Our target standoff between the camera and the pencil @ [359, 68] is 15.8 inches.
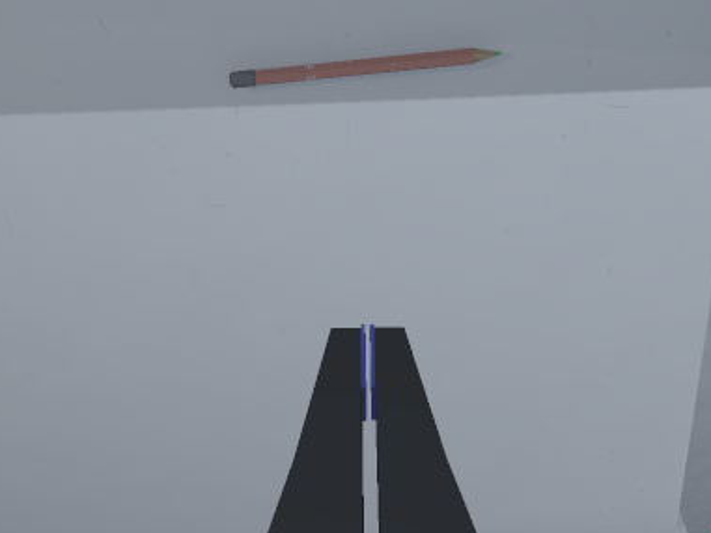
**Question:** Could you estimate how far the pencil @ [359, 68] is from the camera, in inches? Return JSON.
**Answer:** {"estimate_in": 11.6}

